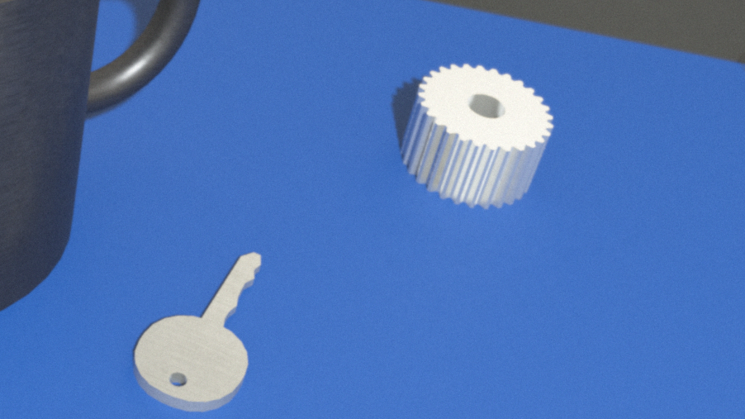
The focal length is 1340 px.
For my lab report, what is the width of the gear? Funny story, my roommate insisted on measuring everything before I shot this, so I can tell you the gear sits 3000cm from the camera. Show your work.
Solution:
3000cm can't be right, so I'll go by the picture.
Distance ≈ 36.2 cm
Edge pixels: (411, 111), (539, 161)
Apparent span = √((539 - 411)² + (161 - 111)²) = 137 px
Physical span = distance · apparent span / focal length = 36.2 · 137 / 1340 = 3.7 cm
